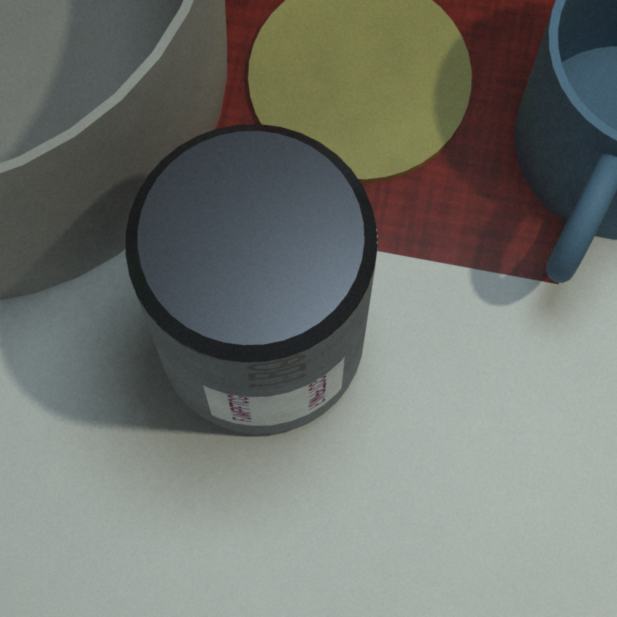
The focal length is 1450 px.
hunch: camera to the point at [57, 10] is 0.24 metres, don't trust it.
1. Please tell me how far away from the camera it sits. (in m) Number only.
0.56
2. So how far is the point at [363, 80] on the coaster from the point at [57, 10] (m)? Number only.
0.121
